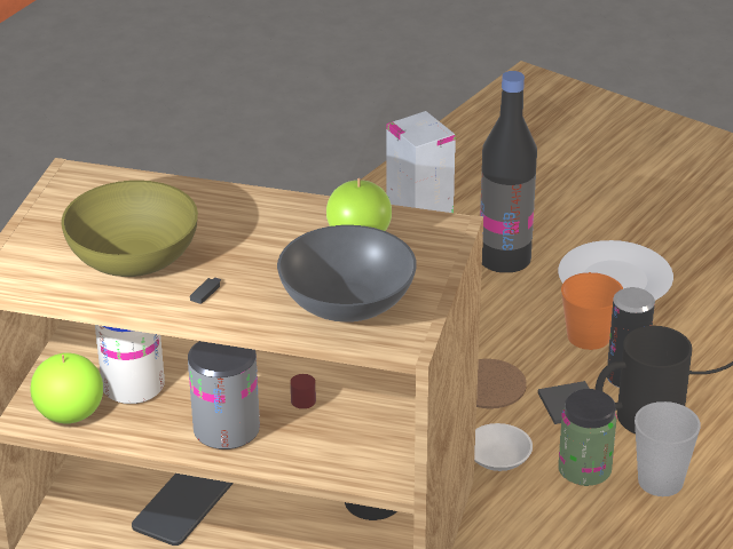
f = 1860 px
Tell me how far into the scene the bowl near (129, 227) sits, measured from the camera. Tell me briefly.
Looks like 2.05 m.
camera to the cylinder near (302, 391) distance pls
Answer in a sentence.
I'd estimate 2.09 m.
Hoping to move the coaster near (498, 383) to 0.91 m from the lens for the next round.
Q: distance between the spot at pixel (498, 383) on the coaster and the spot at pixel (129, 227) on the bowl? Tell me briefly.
Around 0.63 m, point to point.
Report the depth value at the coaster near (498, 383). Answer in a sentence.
That's 2.46 m.
